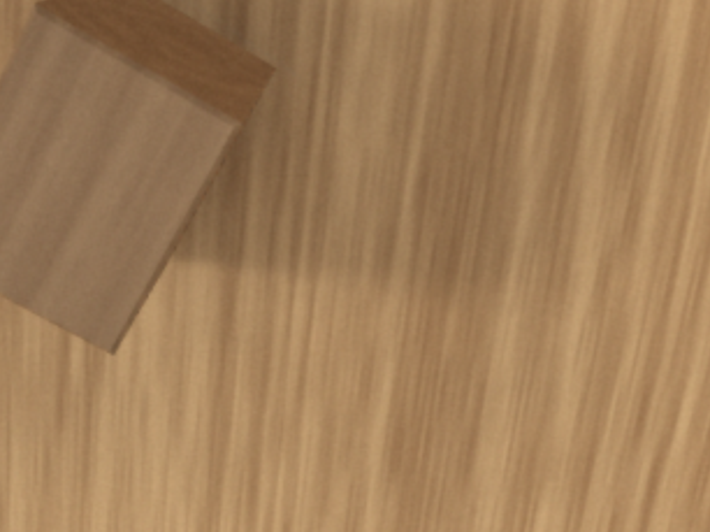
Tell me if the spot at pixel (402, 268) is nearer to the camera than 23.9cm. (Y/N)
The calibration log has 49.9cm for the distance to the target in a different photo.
Y
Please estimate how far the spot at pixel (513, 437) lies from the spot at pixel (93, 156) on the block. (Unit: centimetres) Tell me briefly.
Looks like 7.5cm.
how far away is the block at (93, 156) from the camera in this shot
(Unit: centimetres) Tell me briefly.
It's 12.3cm away.
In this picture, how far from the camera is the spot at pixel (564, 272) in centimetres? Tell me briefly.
The camera is 15.9cm from the spot at pixel (564, 272).
